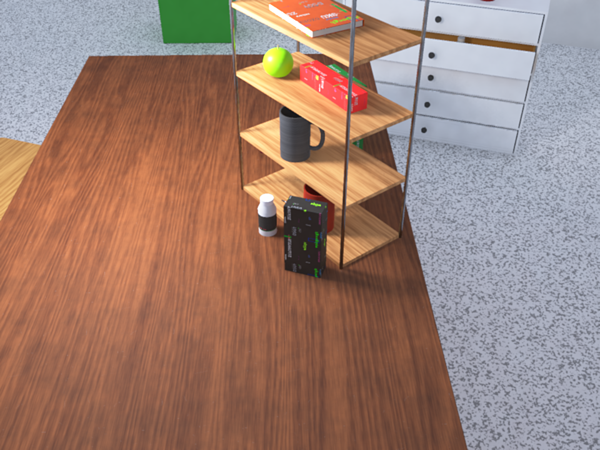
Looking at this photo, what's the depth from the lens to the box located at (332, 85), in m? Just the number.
1.4
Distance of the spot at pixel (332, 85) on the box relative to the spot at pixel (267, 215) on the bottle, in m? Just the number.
0.34
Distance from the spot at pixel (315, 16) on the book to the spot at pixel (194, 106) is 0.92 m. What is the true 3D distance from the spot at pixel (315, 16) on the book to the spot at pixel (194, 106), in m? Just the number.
0.92
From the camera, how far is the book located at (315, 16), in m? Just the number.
1.47
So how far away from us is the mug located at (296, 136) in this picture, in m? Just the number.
1.63
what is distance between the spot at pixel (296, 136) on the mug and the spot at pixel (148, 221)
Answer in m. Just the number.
0.47
